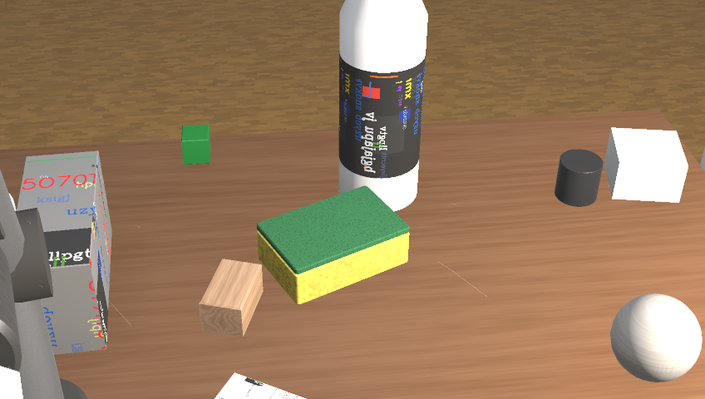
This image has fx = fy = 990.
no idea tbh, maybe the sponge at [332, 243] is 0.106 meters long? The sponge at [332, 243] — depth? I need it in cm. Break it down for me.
Physical size ≈ 12.2 cm
Edge pixels: (267, 268), (398, 217)
Size in the image = √((398 - 267)² + (268 - 217)²) = 141 px
Depth = focal length · physical size / size in the image = 990 · 12.2 / 141 = 85.7 cm
